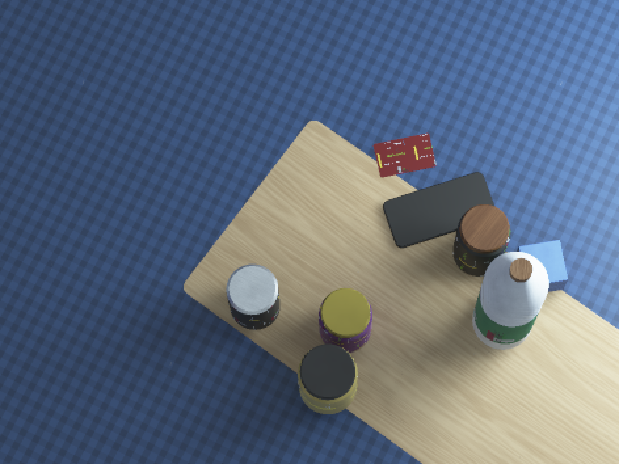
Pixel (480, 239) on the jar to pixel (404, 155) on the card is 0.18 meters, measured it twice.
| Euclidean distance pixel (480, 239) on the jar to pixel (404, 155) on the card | 0.18 meters |
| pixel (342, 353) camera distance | 2.08 meters |
